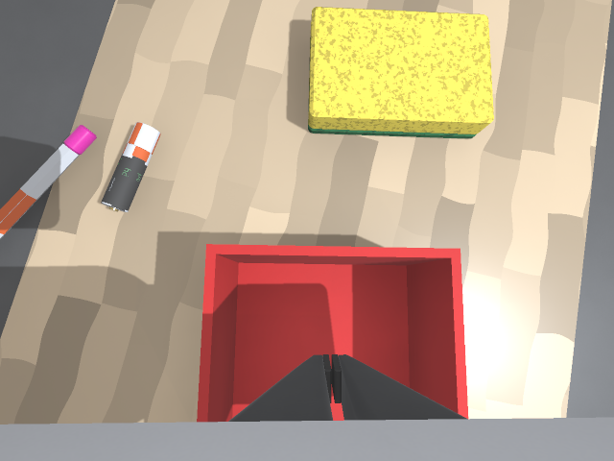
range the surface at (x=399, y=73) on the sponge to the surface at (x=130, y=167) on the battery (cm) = 15.7
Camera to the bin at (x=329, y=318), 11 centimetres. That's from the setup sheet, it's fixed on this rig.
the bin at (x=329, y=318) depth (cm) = 11
